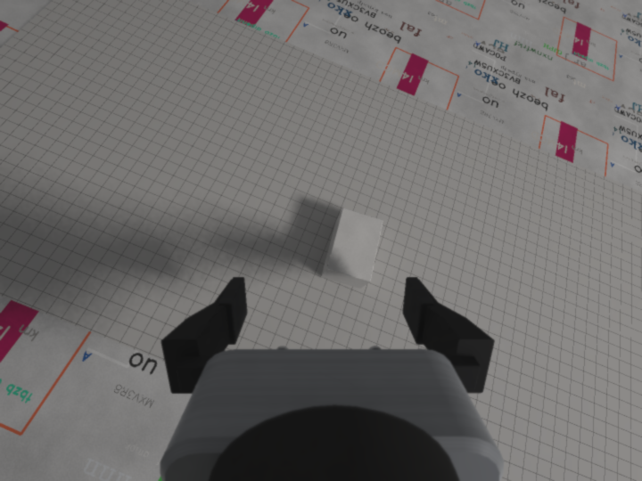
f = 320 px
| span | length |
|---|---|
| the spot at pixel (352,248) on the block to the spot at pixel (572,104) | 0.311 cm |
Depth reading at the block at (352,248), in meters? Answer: Around 0.216 metres.
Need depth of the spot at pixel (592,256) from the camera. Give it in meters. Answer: Around 0.274 metres.
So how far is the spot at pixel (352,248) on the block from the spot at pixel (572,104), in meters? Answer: 0.311 cm can't be right. It looks like about 0.311 metres.
